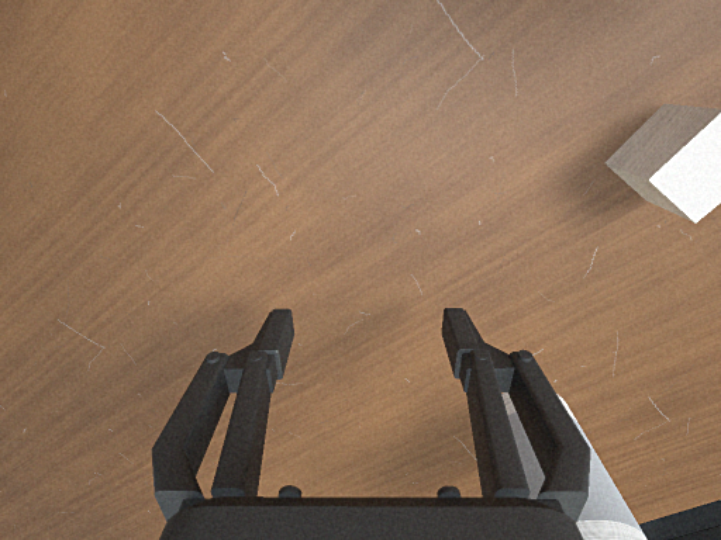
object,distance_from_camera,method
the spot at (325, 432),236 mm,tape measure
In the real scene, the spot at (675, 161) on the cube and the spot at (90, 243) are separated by 244 mm, point to point.
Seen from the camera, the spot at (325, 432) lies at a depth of 236 mm.
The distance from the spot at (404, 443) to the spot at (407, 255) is 136 mm.
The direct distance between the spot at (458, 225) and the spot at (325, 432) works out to 157 mm.
